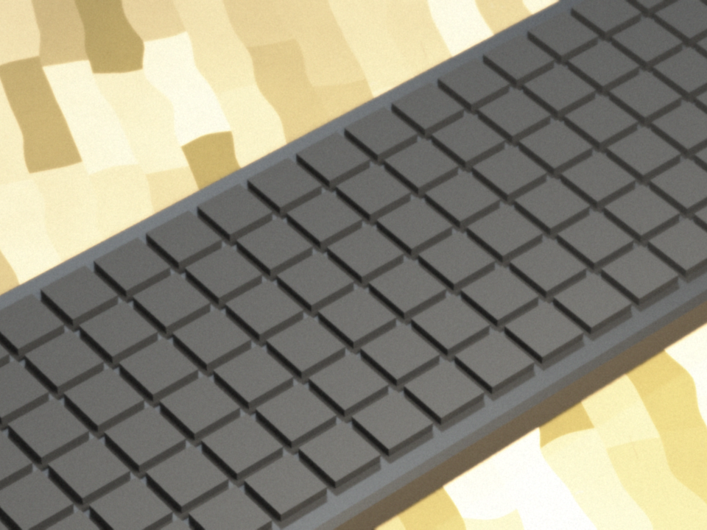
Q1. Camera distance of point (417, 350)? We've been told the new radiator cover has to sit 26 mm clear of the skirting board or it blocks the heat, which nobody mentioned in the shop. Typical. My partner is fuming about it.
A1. Approx. 839 mm

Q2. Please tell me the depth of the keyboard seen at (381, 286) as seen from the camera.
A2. Approx. 857 mm

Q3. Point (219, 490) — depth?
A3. Approx. 802 mm

